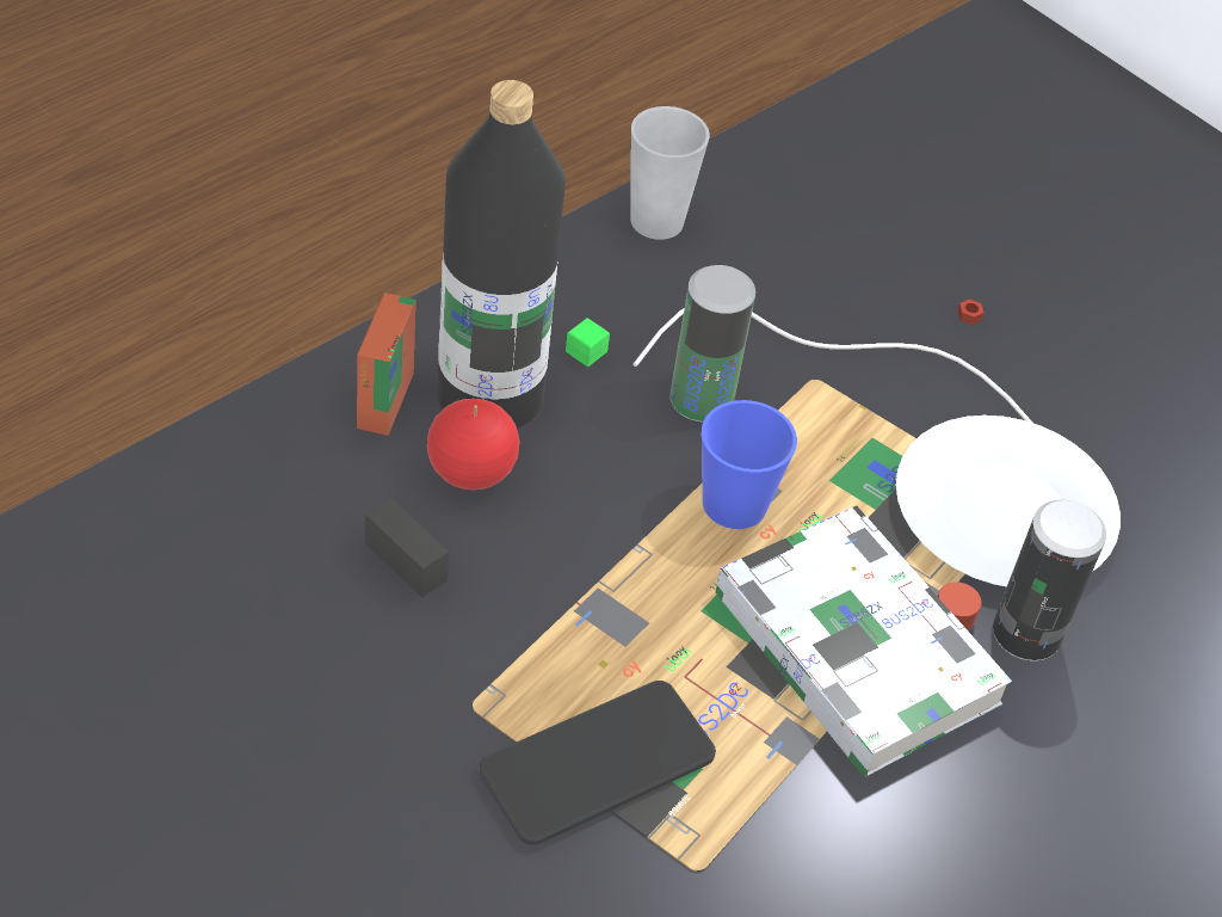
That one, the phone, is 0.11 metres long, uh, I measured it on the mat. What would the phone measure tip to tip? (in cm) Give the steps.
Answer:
Actual span = 11.0 cm (your figure)
So the length is 11.0 cm.
